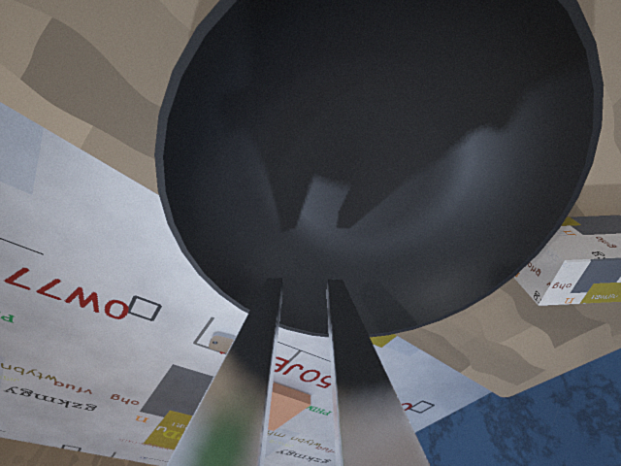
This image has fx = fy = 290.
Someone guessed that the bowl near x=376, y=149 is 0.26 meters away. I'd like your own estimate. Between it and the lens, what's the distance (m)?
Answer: 0.14
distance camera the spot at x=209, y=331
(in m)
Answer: 0.22
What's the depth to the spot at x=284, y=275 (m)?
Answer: 0.17
